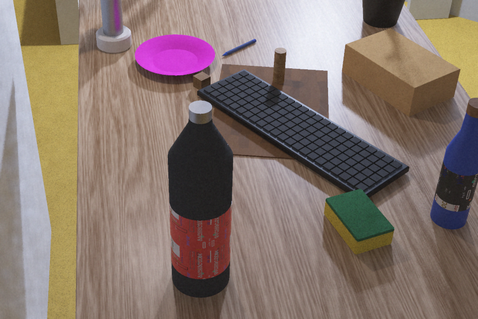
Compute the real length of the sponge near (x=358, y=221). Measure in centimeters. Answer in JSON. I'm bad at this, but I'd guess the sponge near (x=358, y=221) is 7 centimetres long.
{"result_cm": 11}

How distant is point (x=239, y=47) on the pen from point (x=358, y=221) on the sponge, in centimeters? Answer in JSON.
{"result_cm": 62}

